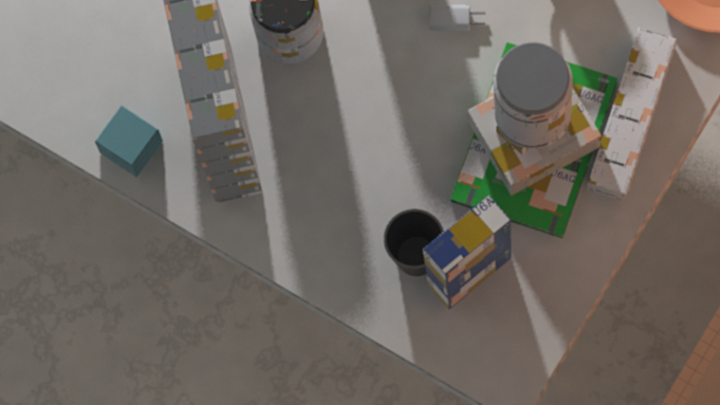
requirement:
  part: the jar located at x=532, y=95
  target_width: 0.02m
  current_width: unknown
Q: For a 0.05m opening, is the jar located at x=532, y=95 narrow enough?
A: no
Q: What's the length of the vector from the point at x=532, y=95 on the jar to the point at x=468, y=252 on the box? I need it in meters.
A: roughly 0.19m
